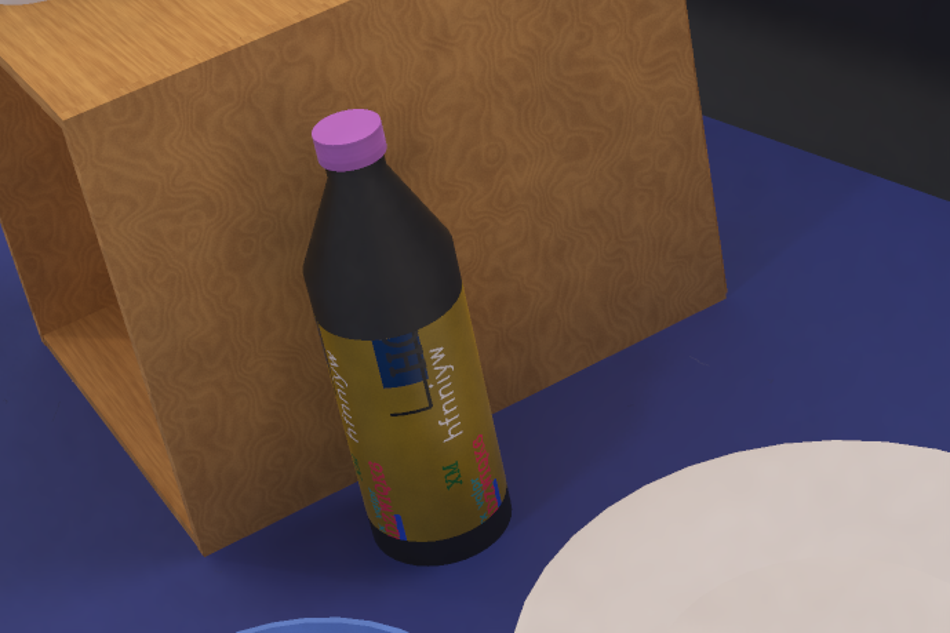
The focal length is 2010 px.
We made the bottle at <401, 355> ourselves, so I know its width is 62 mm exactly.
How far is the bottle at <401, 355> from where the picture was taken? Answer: It's 822 mm away.
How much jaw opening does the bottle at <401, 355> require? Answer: 62 mm
